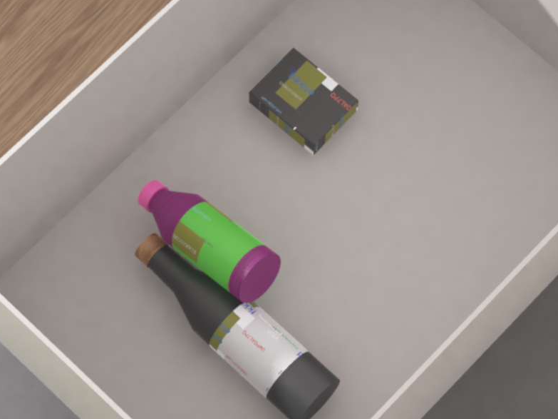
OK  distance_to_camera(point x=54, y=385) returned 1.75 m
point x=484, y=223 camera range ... 1.87 m.
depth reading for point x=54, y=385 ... 1.75 m.
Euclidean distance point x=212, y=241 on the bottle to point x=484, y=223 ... 0.3 m.
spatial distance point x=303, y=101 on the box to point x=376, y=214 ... 0.14 m.
